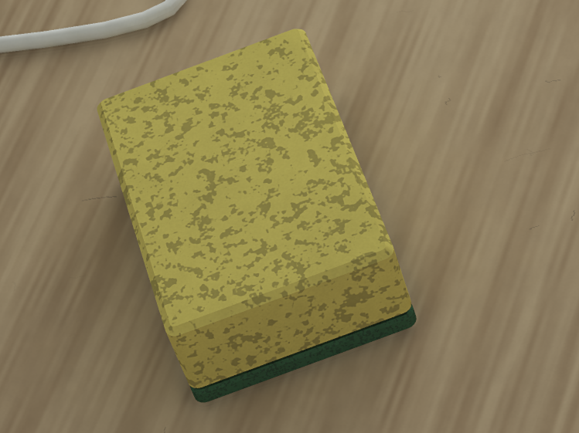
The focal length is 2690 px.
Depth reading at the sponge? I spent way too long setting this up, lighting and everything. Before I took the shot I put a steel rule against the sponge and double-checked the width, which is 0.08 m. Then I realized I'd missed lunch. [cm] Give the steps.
Actual span = 8.0 cm (your figure)
Edges: (142, 255), (363, 174)
Span in pixels = √((363 − 142)² + (255 − 174)²) = 235 px
Depth = focal length × actual span / span in pixels = 2690 × 8.0 / 235 = 91.6 cm
